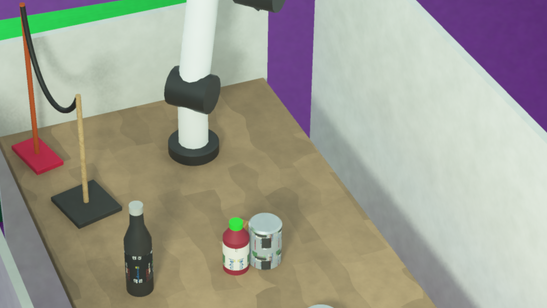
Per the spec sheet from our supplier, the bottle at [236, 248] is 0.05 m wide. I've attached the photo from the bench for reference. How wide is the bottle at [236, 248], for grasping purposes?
0.05 m
